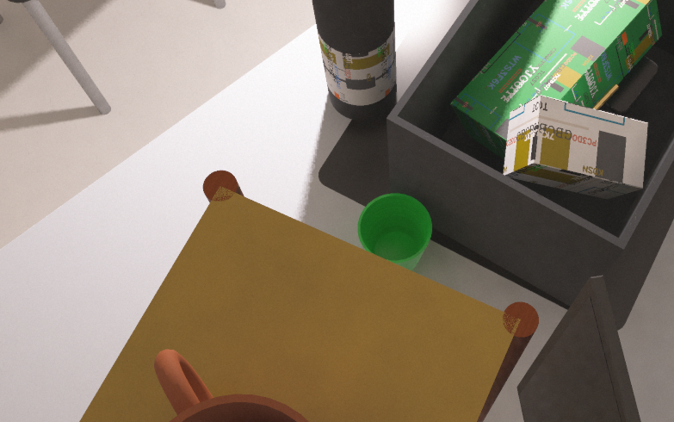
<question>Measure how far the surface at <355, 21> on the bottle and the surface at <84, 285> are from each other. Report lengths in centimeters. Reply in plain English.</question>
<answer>About 45 cm apart.</answer>
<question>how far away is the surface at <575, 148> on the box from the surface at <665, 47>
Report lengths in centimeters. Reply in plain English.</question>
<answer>The distance is about 37 cm.</answer>
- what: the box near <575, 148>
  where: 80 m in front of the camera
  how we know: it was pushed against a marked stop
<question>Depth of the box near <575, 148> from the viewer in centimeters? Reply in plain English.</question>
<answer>It looks closer to 80 cm, so I'd double-check that 80 m.</answer>
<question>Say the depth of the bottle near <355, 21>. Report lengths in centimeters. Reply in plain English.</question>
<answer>I'd estimate 88 cm.</answer>
